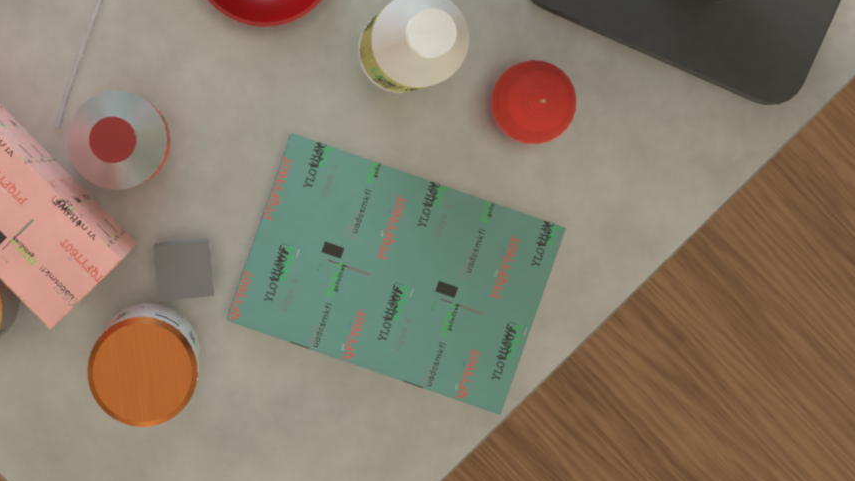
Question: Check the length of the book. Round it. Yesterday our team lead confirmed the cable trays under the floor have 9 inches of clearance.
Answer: 8 inches

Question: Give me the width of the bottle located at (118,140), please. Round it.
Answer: 3 inches

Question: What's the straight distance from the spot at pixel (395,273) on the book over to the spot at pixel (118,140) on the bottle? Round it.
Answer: 10 inches

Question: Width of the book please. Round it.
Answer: 6 inches

